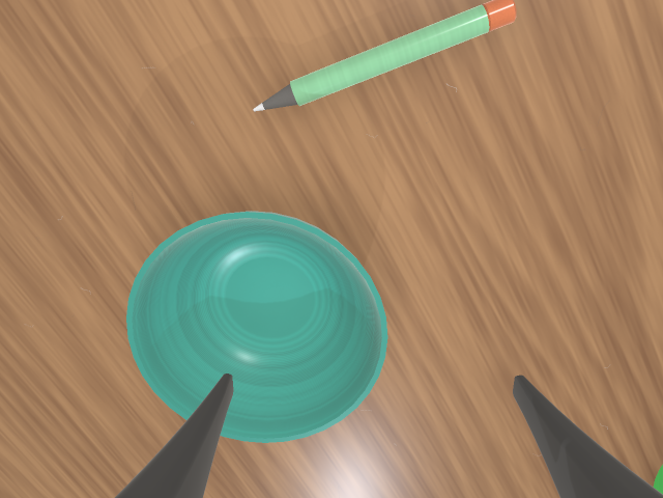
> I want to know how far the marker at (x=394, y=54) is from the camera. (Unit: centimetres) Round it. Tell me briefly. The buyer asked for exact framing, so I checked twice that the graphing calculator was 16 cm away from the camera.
Maybe 24 cm.
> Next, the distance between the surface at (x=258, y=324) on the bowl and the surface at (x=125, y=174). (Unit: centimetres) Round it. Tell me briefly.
~12 cm
